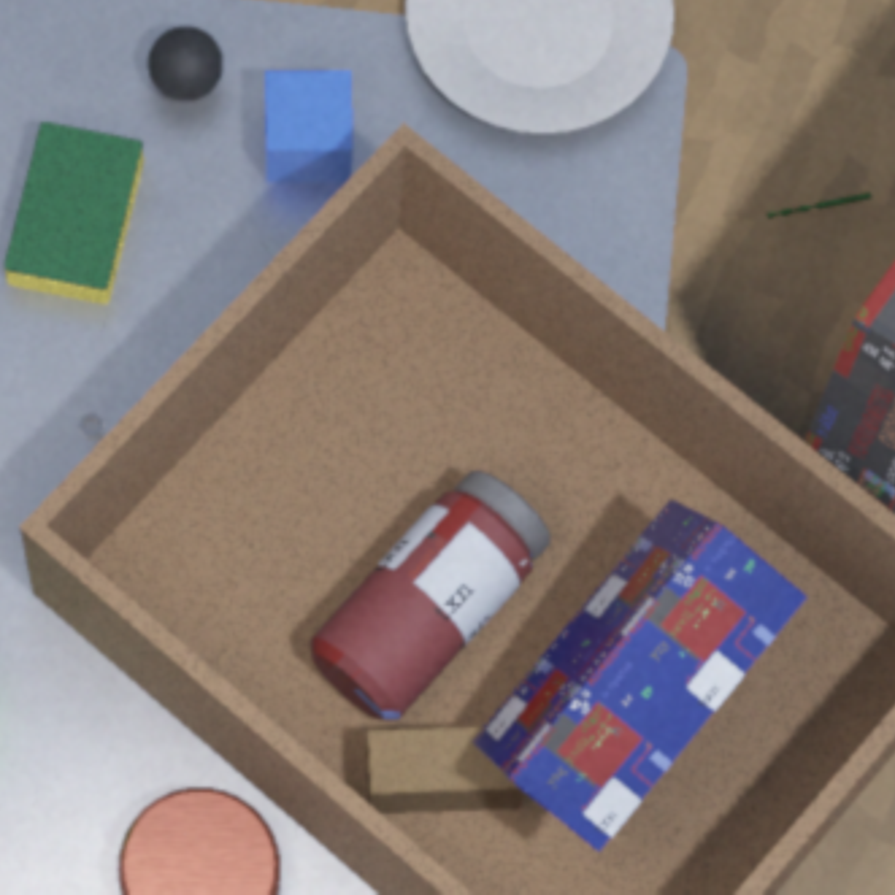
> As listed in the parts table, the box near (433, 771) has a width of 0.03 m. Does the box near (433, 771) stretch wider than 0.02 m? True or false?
True.
